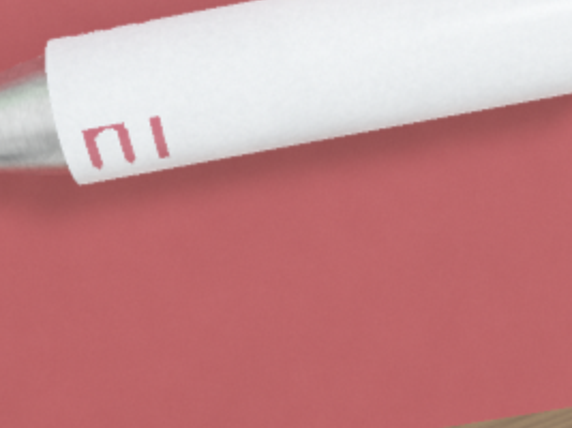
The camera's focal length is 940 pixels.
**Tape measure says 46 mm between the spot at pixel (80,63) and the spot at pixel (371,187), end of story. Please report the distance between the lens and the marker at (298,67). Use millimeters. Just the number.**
108

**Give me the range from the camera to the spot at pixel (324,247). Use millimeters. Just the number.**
136

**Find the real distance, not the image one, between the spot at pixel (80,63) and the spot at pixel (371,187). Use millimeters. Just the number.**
46

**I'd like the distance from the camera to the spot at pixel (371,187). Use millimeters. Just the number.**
134

